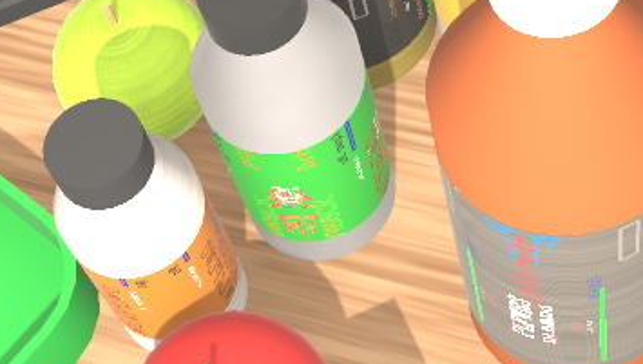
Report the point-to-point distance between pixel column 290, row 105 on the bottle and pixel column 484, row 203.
7.6 cm

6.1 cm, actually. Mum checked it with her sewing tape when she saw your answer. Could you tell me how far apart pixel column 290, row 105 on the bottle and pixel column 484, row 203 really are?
6.1 cm

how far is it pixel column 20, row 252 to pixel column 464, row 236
14.9 cm

